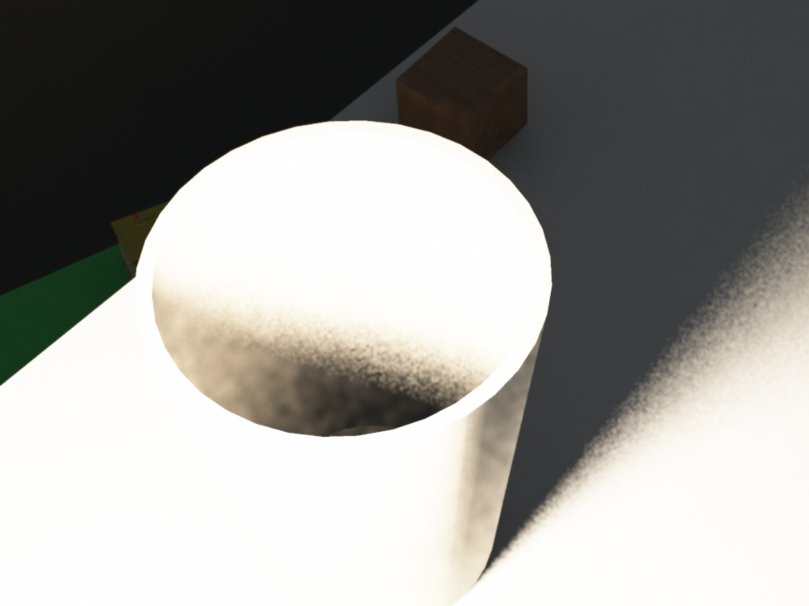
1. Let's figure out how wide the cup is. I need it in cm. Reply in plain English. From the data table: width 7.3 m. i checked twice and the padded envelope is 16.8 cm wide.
That 7.3 m doesn't fit this picture. I'd estimate 7.3 cm.
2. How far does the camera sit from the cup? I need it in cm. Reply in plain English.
Its depth is about 44.2 cm.
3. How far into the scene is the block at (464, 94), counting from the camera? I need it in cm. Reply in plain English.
Close to 49.5 cm.
